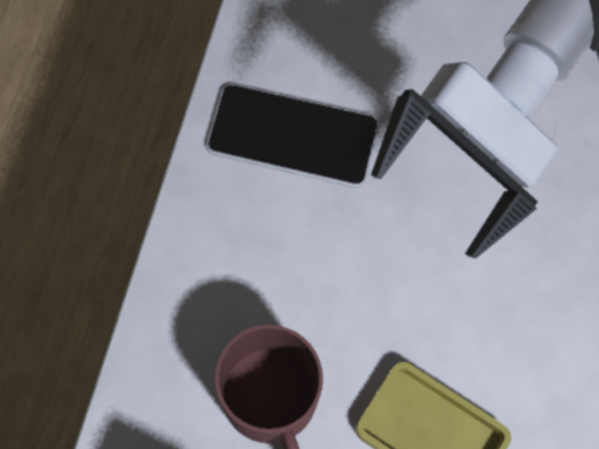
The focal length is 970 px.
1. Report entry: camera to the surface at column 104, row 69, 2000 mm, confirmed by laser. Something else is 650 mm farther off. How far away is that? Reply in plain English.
It works out to 2650 mm.
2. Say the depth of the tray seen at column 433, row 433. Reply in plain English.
The distance from the camera to the tray seen at column 433, row 433 is 1051 mm.
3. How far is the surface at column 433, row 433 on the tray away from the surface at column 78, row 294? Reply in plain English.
The Euclidean distance from the surface at column 433, row 433 on the tray to the surface at column 78, row 294 measures 992 mm.
